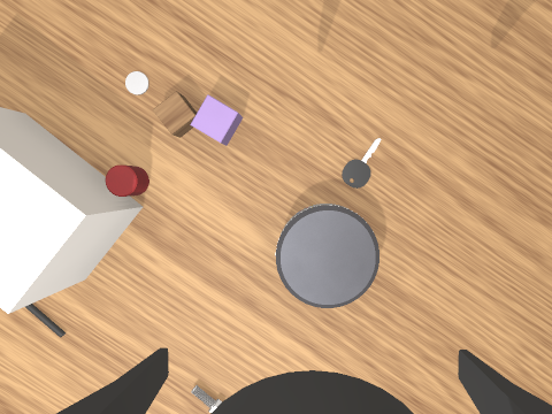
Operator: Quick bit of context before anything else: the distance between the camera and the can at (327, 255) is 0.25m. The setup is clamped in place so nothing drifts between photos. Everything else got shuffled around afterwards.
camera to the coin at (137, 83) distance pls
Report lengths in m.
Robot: About 0.276m.
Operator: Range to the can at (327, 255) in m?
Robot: 0.25m.
